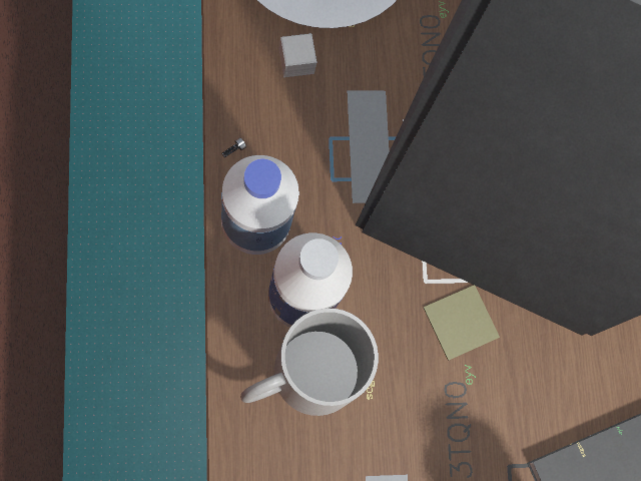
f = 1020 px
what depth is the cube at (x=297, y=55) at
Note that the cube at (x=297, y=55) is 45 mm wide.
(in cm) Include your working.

True size ≈ 4.5 cm (given)
Edge pixels: (281, 57), (315, 53)
Apparent size = √((315 - 281)² + (57 - 53)²) = 34 px
Depth = focal length · true size / apparent size = 1020 · 4.5 / 34 = 135.0 cm
